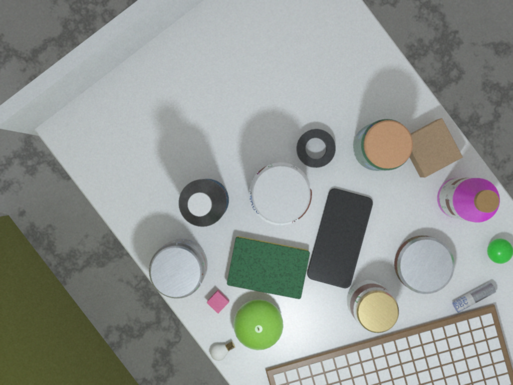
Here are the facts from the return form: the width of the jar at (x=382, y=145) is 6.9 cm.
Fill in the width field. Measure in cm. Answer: 6.9 cm
